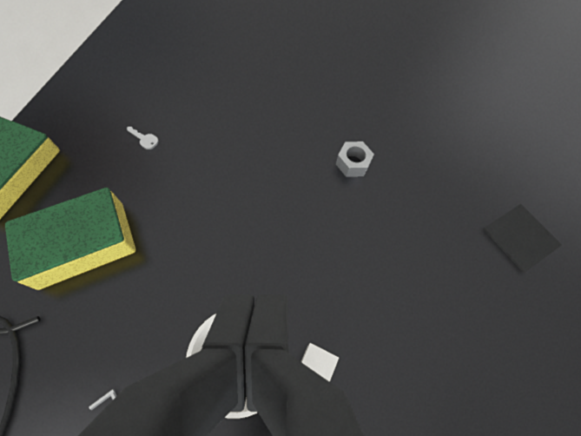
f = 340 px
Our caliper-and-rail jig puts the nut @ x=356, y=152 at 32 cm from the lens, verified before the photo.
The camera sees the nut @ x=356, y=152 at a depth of 32 cm.
